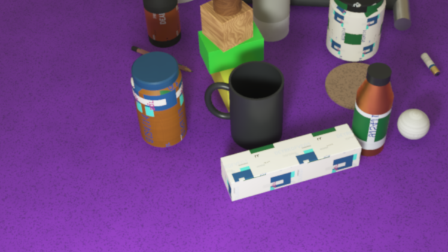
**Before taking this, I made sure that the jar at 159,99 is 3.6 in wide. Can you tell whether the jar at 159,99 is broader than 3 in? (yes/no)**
Yes.

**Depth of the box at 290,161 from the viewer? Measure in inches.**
49.2 in.

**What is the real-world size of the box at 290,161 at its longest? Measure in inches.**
10.2 in.

